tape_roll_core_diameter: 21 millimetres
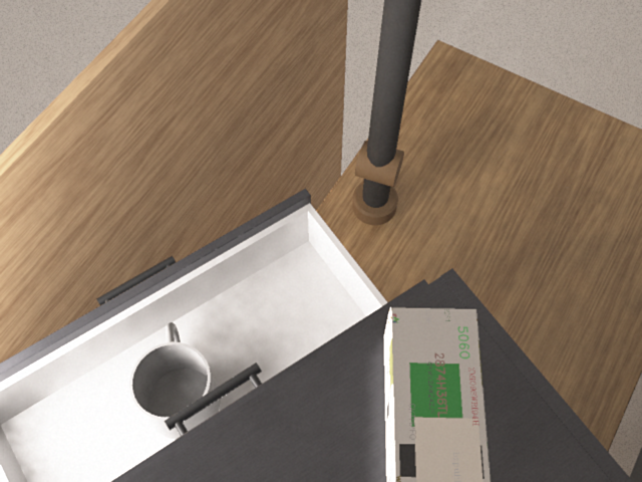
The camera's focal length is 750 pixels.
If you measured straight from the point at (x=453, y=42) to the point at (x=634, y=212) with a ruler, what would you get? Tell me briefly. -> roughly 1383 millimetres
